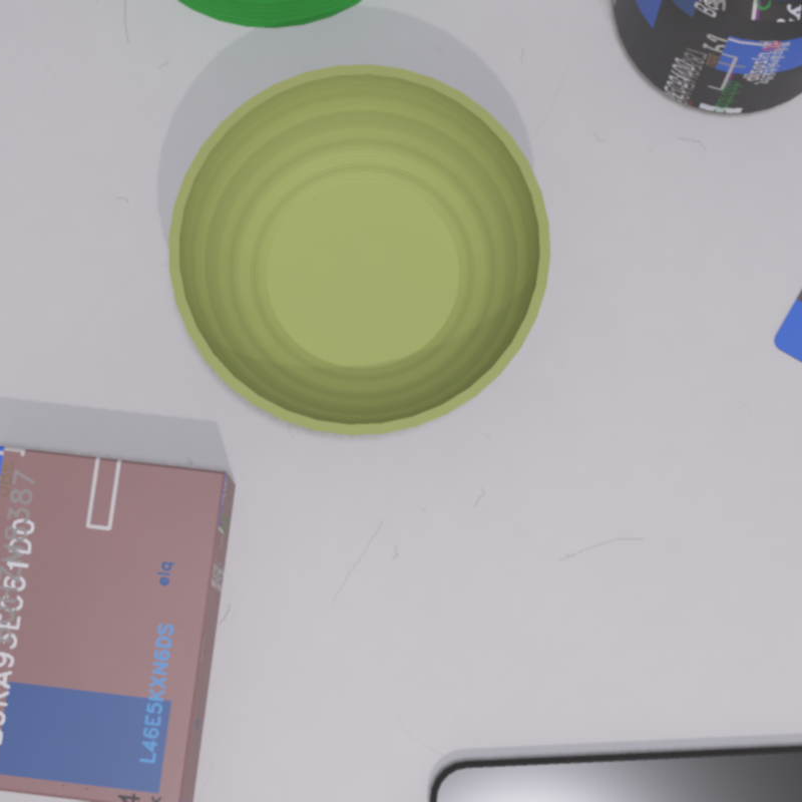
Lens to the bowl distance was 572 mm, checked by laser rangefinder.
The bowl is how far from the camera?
572 mm
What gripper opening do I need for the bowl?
107 mm
